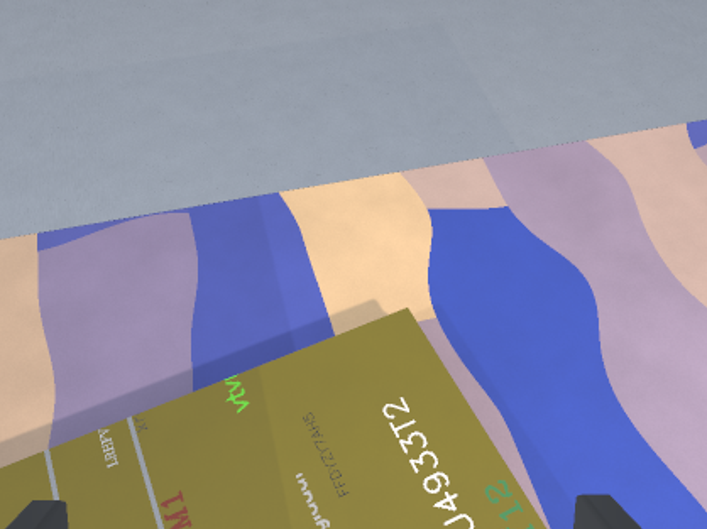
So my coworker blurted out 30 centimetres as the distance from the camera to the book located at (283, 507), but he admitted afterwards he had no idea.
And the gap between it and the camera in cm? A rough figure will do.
approximately 23 centimetres

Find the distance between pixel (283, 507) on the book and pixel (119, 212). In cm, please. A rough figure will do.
approximately 120 centimetres

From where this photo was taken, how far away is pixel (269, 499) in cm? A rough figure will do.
approximately 24 centimetres

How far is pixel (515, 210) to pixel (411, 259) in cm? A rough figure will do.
approximately 6 centimetres

